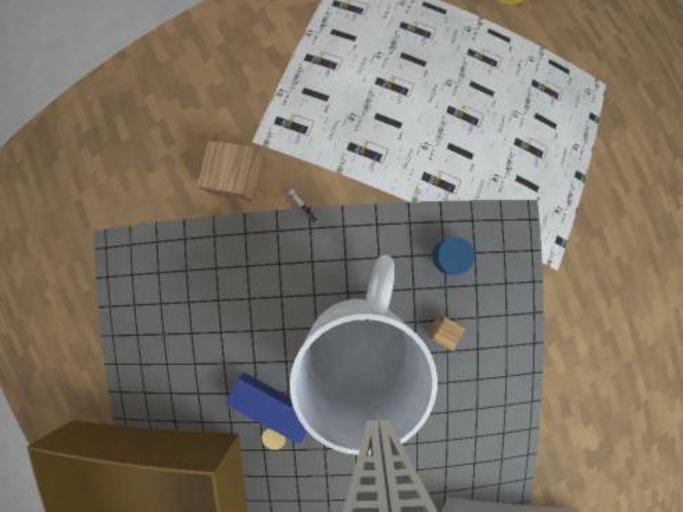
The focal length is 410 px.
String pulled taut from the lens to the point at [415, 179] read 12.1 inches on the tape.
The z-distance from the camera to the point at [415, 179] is 12.1 inches.
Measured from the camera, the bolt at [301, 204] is 11.9 inches away.
